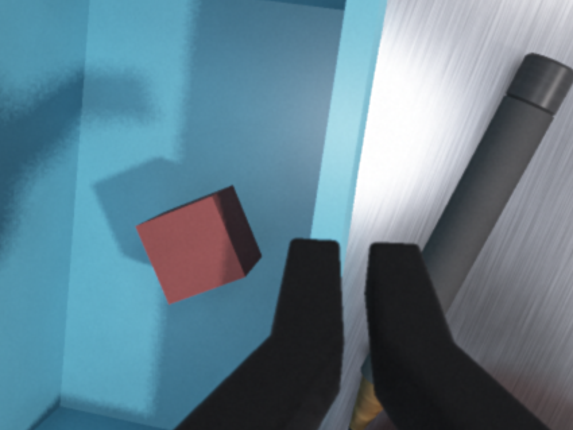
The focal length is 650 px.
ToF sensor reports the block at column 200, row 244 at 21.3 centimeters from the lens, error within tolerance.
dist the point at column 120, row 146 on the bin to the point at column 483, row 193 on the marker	13.1 centimeters.
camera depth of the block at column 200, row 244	21.3 centimeters.
